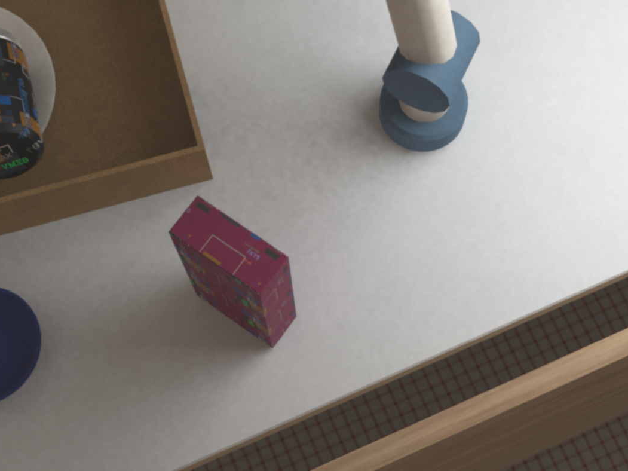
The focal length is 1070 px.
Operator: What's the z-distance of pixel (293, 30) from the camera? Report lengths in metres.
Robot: 1.136
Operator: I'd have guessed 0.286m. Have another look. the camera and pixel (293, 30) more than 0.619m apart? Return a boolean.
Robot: True
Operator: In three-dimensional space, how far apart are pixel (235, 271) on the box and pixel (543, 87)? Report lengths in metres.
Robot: 0.436
